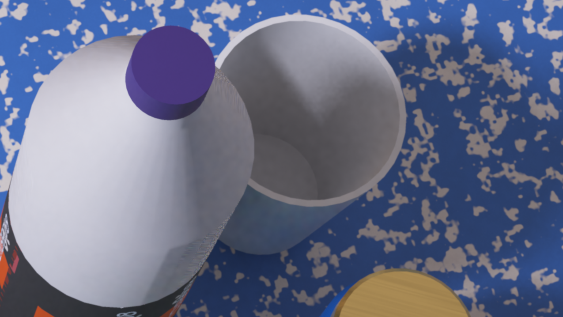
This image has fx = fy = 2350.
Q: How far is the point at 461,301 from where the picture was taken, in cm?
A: 101.5 centimetres
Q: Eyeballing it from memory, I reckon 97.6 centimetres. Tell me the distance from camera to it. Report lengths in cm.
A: 101.5 centimetres
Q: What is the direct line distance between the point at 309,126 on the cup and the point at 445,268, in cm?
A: 9.9 centimetres
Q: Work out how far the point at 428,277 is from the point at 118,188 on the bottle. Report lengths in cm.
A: 19.6 centimetres
